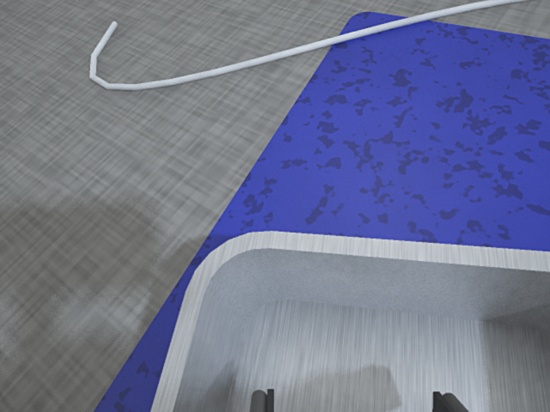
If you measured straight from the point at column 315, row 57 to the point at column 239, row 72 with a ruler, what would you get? 4.4 cm.
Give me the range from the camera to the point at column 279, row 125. 20.9 cm.
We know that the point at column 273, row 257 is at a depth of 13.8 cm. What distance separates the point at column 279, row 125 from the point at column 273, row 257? 11 cm.
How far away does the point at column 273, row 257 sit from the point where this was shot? 13.8 cm.
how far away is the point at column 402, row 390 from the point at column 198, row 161 14.7 cm.
